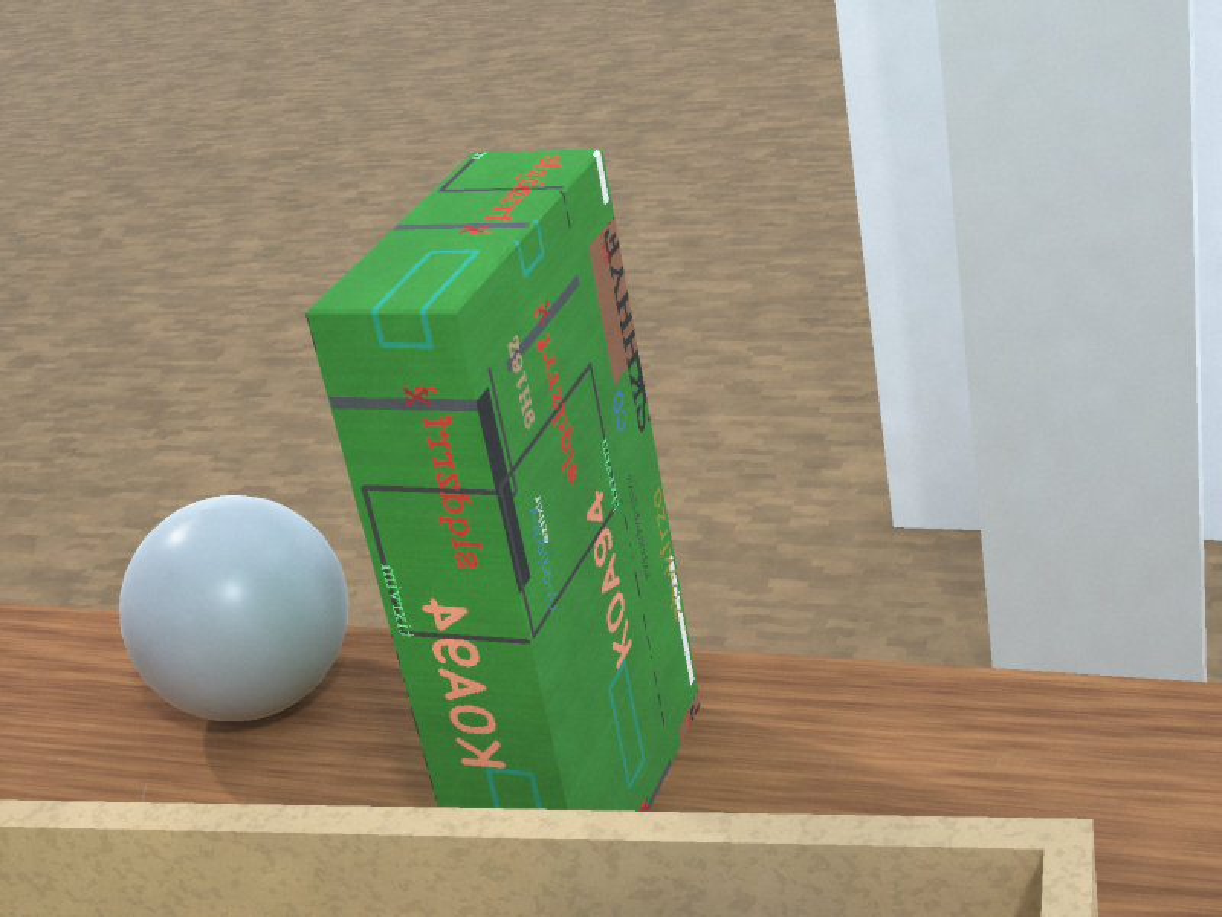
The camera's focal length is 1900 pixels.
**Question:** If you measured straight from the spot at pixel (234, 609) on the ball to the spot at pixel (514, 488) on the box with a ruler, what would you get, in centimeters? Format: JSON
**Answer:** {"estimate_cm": 14.6}

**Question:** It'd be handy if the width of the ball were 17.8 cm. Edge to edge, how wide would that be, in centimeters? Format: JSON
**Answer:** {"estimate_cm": 6.5}

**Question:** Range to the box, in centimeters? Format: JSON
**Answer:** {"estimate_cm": 41.7}

